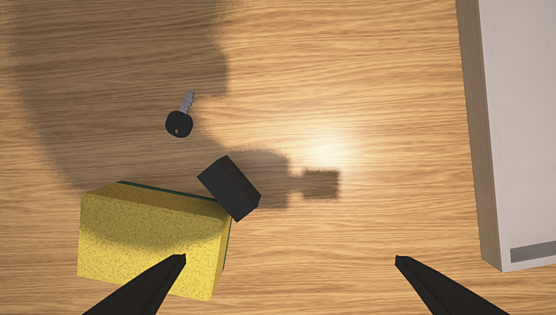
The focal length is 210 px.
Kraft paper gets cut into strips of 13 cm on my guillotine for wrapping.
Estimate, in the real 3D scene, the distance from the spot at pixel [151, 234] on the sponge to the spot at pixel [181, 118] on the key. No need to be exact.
9 cm
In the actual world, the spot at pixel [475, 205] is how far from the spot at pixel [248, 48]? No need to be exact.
23 cm
